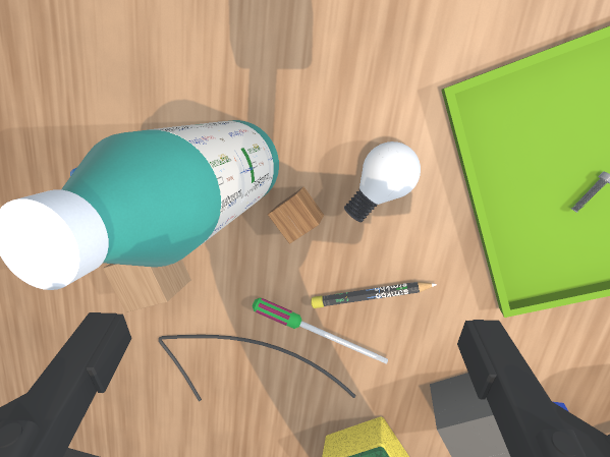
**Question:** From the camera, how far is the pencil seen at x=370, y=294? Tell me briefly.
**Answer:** Close to 0.287 meters.

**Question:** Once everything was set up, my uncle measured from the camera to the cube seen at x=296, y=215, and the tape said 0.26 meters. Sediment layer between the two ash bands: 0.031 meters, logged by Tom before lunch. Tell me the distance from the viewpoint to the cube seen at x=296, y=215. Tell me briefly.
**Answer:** 0.26 meters from the camera.

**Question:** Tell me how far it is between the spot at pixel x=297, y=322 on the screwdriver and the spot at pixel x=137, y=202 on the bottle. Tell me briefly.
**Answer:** I get 0.191 meters.

